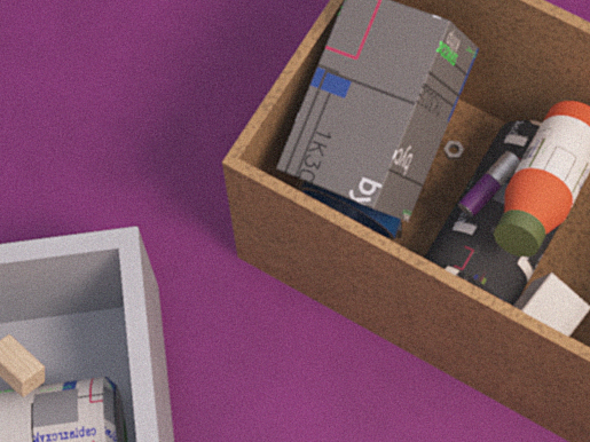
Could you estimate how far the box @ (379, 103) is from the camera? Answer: I'd say 0.829 m.
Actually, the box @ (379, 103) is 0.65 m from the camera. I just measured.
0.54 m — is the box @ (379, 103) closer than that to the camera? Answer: no
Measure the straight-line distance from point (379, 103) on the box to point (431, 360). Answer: Straight line: 0.164 m.
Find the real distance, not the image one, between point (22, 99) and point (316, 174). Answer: I get 0.239 m.
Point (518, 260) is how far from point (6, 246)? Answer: I get 0.265 m.
